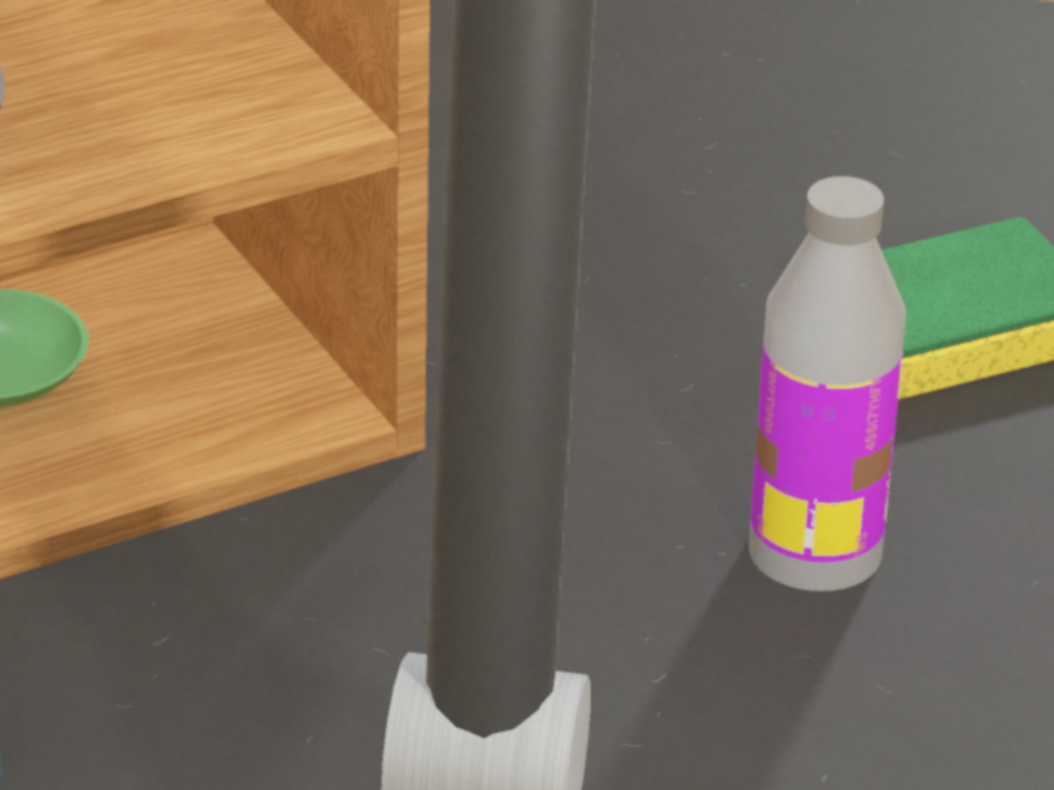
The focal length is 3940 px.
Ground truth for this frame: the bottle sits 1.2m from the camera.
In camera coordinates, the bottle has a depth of 1.2m.
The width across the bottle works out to 0.04m.
